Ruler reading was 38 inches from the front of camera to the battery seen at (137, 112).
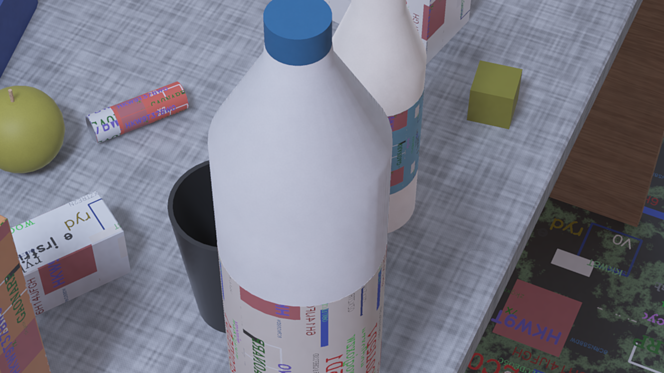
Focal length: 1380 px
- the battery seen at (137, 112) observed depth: 38 inches
